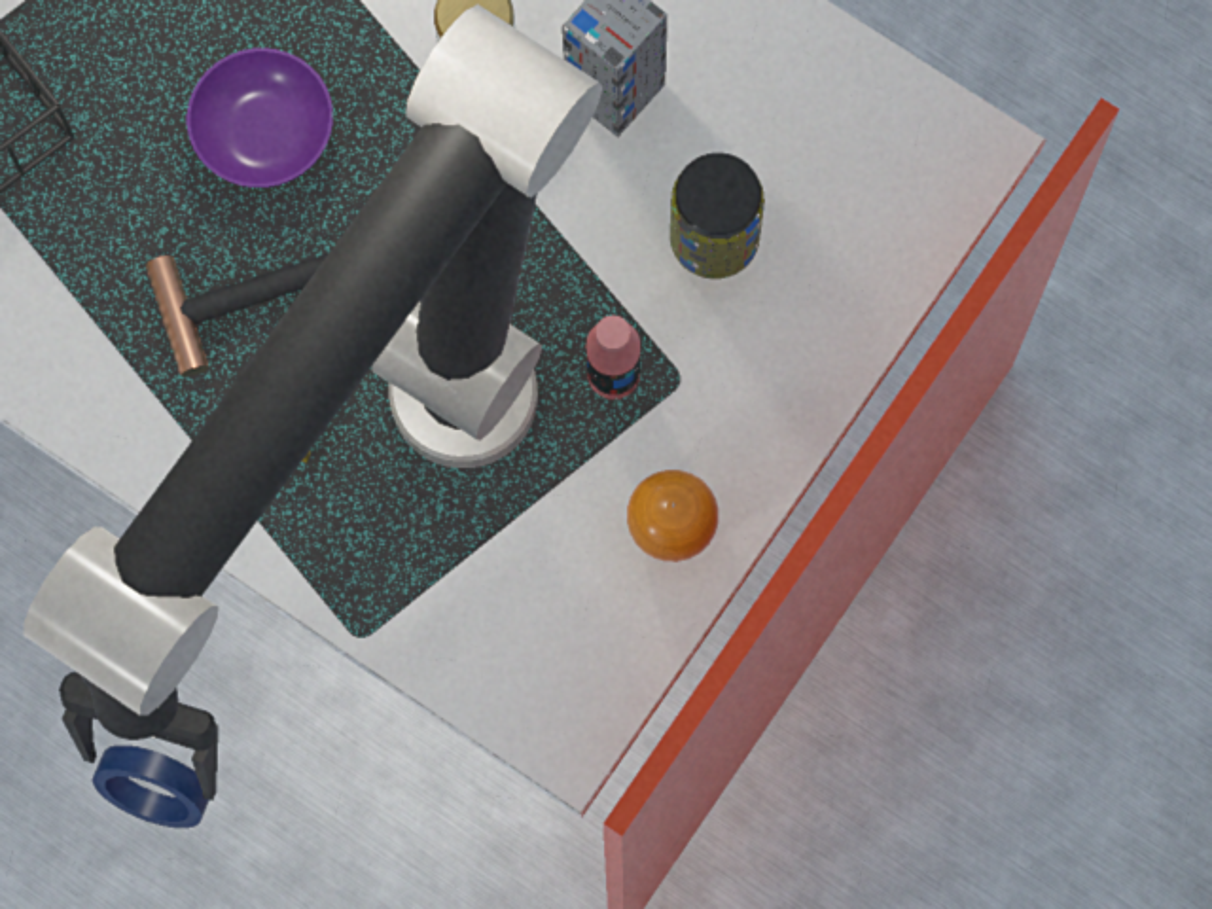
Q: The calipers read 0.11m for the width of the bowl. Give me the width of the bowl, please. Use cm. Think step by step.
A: Actual size: about 11.0 cm (your figure)
No estimate is needed, so the answer is 11.0 cm.
